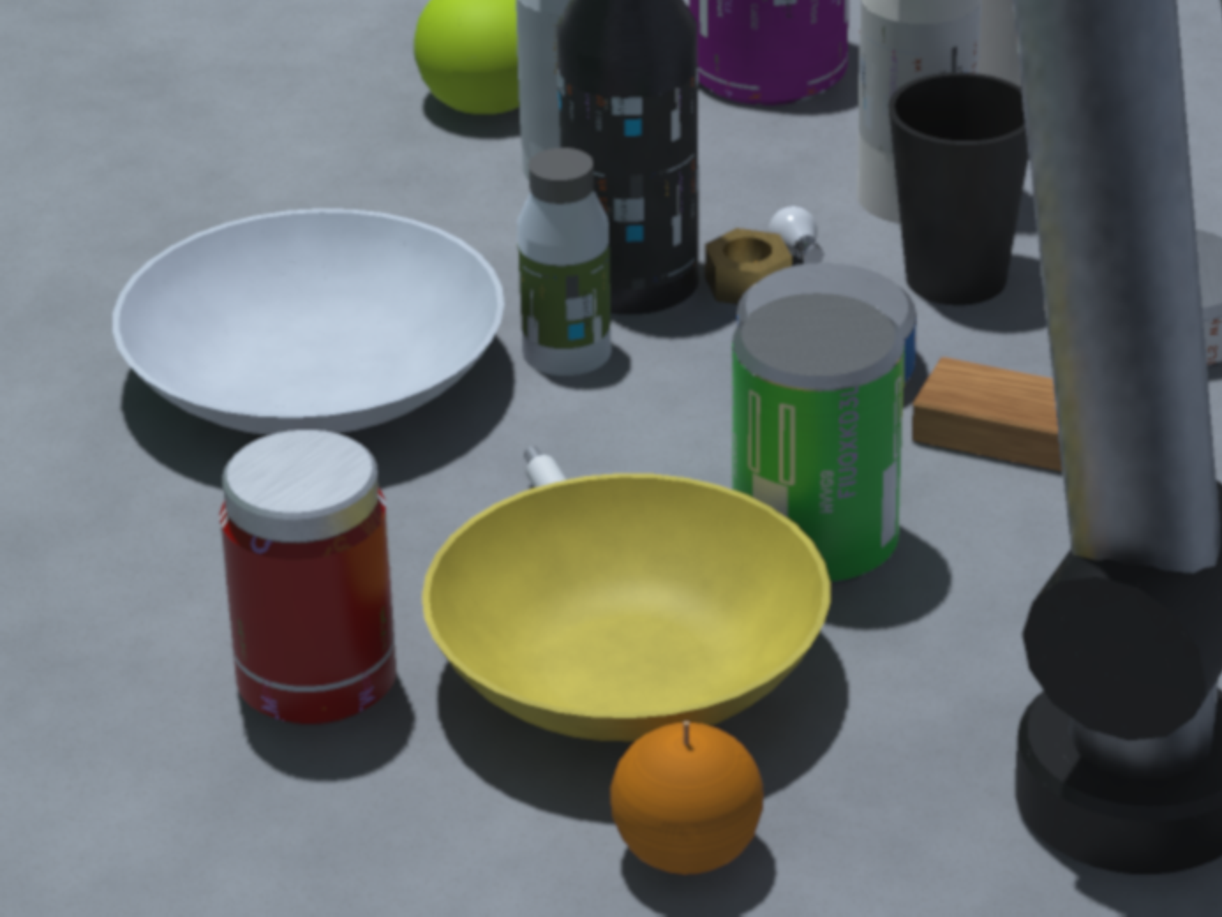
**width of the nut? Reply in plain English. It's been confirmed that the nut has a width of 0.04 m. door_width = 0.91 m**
The stated value is 0.04 m.

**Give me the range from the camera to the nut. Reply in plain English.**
The camera is 1.64 m from the nut.

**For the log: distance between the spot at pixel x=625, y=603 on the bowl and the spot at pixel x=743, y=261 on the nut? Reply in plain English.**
It comes to 0.26 m.

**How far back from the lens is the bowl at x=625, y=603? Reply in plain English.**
The camera is 1.43 m from the bowl at x=625, y=603.

